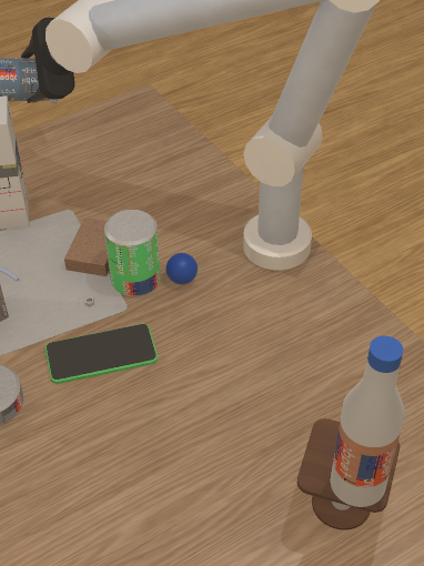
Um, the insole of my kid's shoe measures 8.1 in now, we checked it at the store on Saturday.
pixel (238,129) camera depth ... 110.6 in
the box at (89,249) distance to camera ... 53 in
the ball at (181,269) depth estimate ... 51.1 in
